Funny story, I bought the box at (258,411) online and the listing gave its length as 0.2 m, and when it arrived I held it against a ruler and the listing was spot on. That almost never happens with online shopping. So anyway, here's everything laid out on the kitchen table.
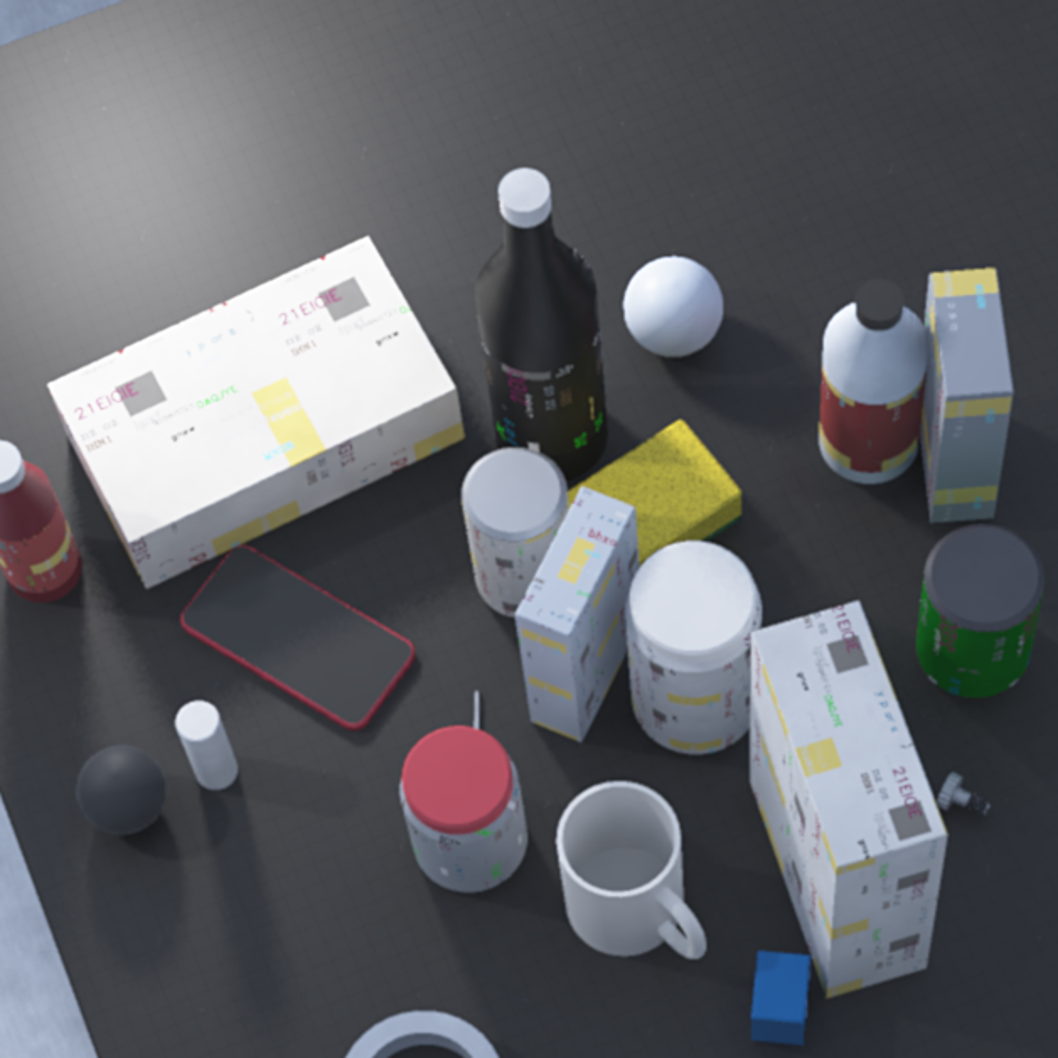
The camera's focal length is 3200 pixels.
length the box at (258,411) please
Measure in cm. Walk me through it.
Real size = 20.0 cm (your figure)
Answer: 20.0 cm
